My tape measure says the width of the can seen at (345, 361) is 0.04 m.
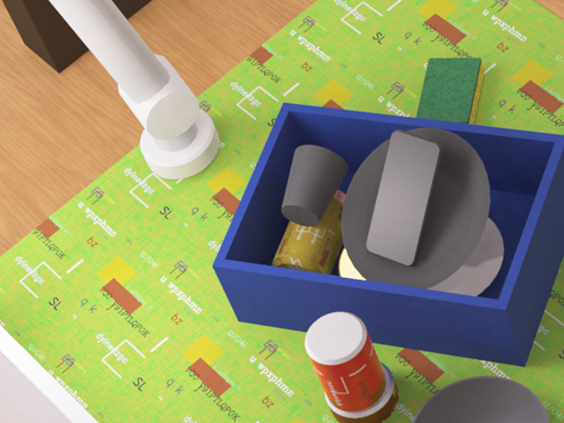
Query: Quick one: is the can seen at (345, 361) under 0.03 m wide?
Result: no
